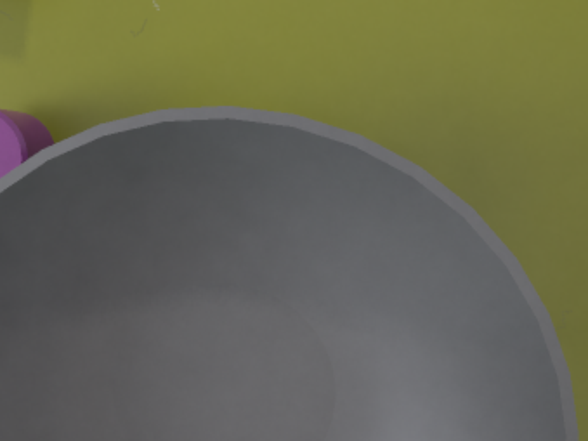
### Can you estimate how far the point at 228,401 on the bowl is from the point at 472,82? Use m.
About 0.13 m

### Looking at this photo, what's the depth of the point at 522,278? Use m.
About 0.168 m

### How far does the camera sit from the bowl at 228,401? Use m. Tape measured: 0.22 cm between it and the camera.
It looks closer to 0.22 m, so I'd double-check that 0.22 cm.

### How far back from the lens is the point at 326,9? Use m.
About 0.212 m

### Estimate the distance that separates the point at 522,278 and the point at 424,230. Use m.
About 0.028 m

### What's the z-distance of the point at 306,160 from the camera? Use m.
About 0.178 m

